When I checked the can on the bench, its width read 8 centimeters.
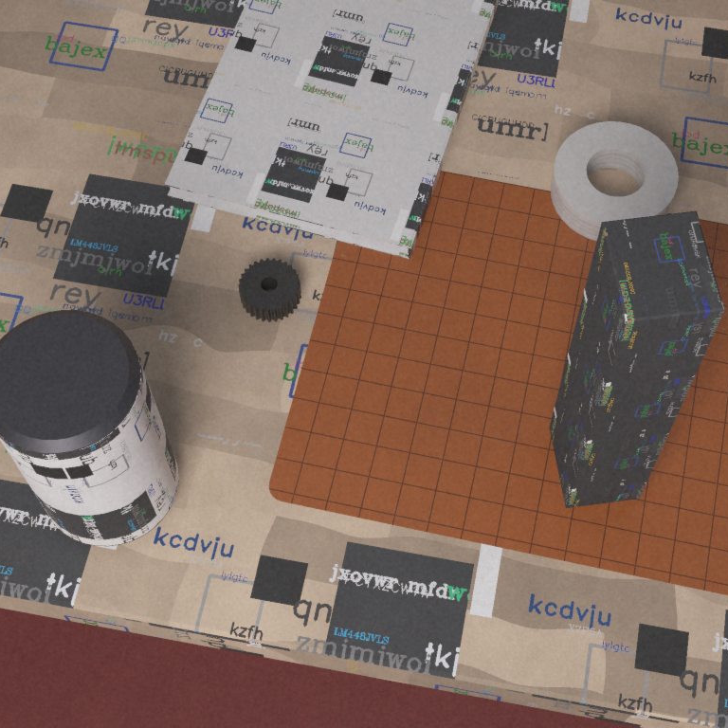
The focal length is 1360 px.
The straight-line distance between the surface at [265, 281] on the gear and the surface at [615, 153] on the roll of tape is 26 centimeters.
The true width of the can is 8 centimeters.
